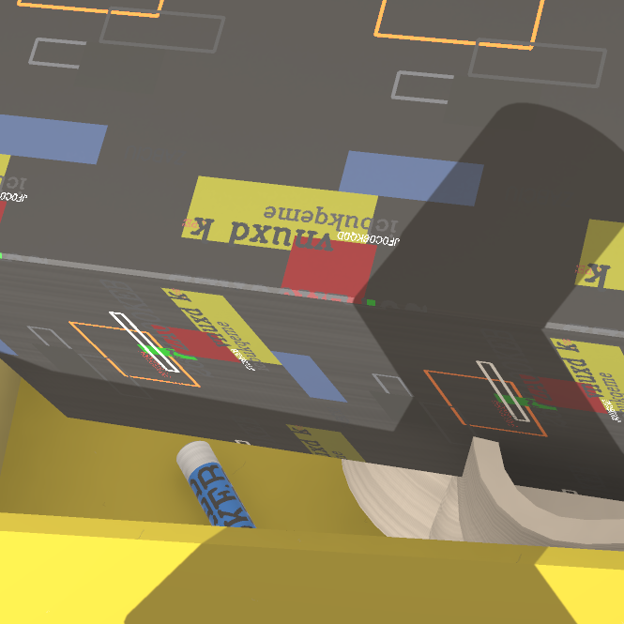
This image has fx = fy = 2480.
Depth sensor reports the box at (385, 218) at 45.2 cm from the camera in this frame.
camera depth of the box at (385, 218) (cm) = 45.2
